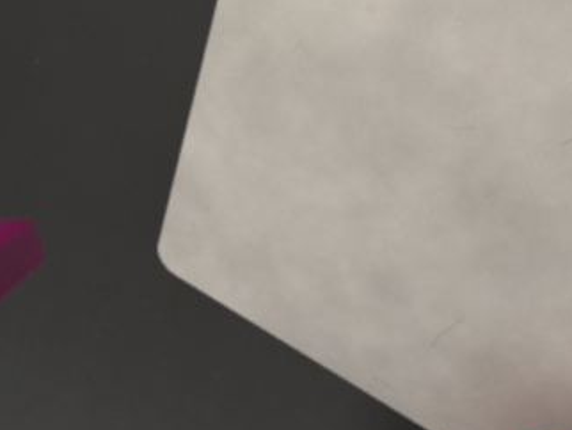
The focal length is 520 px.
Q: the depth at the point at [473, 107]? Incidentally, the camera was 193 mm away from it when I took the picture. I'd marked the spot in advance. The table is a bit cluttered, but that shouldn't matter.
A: 193 mm
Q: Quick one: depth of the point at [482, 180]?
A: around 208 mm
